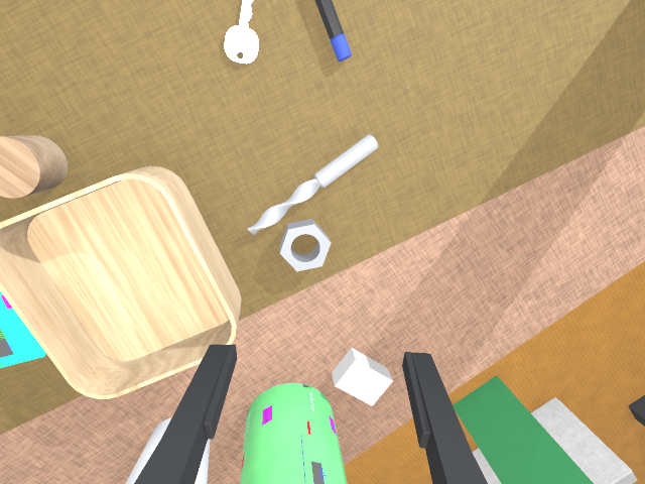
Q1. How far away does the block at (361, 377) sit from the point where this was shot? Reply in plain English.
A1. I'd say 0.304 m.

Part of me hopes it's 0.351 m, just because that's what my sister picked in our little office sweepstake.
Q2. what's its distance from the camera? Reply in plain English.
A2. The block at (361, 377) sits about 0.304 m away.

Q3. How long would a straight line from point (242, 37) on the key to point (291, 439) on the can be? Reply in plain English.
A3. Roughly 0.264 m in a straight line.

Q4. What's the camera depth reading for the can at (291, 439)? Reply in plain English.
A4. Approximately 0.26 m.

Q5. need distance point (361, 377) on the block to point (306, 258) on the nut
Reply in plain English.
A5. roughly 0.107 m

